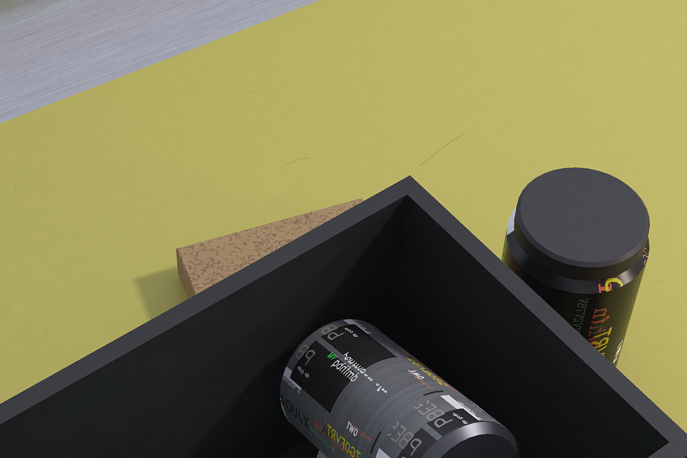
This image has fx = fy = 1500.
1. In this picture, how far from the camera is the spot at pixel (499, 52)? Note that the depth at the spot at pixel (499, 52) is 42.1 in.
You said it's 42.1 in.
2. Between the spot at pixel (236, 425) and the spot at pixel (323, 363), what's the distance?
Straight line: 3 in.
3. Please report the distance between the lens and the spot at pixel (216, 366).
The camera is 28.9 in from the spot at pixel (216, 366).
